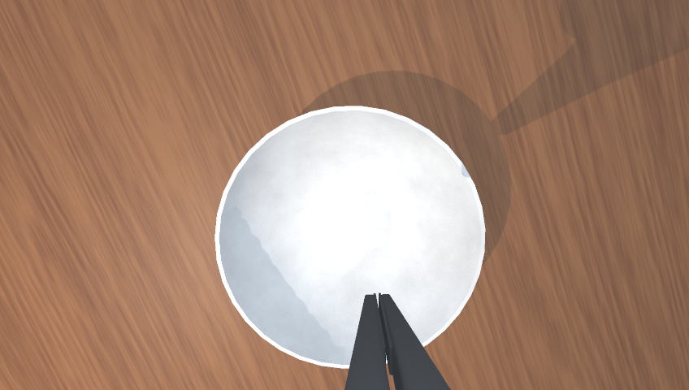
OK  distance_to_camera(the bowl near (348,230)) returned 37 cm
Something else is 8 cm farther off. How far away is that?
45 cm
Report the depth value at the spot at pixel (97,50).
34.3 cm
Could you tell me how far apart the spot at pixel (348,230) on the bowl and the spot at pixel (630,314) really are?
38.2 cm
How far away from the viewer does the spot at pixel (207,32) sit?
34.3 cm
